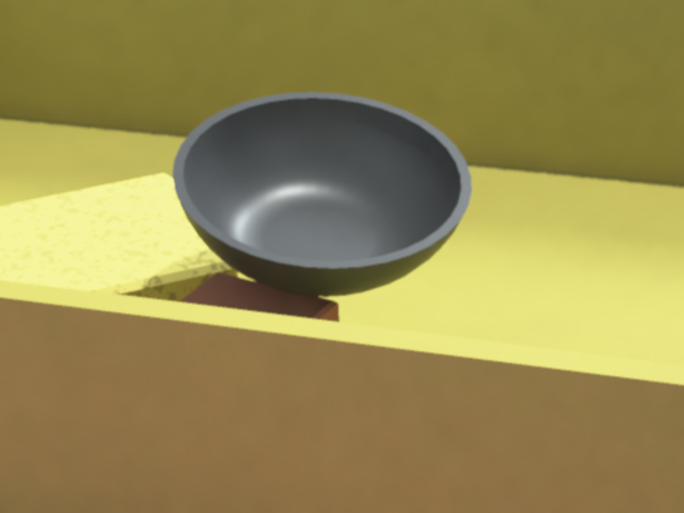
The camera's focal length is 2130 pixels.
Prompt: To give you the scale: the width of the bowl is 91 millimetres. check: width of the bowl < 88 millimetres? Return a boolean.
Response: False

